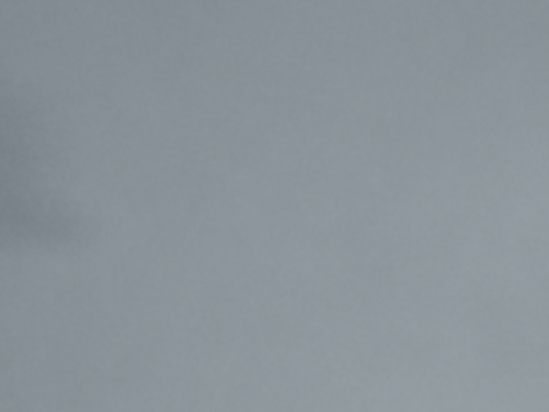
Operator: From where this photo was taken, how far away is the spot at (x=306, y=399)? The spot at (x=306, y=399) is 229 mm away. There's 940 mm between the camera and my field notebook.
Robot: 229 mm.
